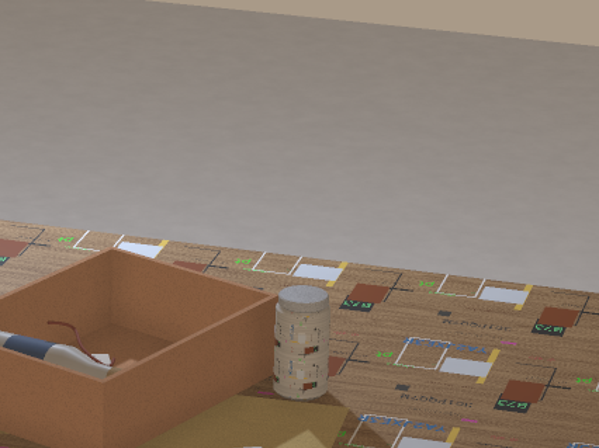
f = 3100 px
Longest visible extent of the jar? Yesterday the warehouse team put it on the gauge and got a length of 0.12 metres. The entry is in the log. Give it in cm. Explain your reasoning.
Physical span = 12.0 cm (from the question)
There's nothing to calculate: the length is 12.0 cm.
